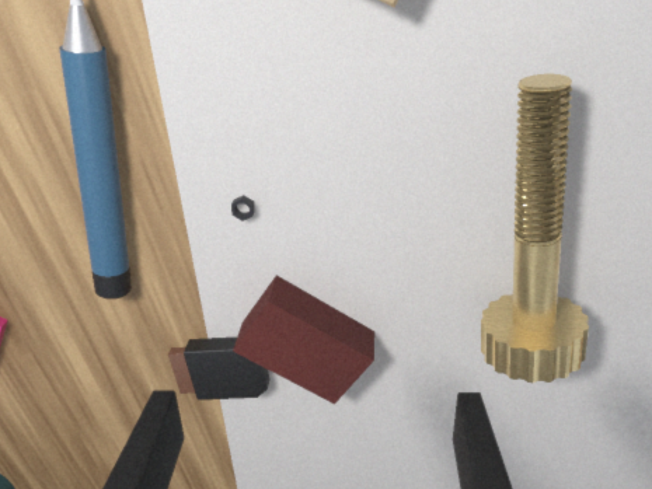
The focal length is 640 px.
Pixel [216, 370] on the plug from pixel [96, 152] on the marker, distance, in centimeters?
12.5 cm
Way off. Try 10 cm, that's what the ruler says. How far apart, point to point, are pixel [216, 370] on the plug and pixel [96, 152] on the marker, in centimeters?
10 cm
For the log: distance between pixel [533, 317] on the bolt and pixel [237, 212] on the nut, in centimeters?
11.3 cm
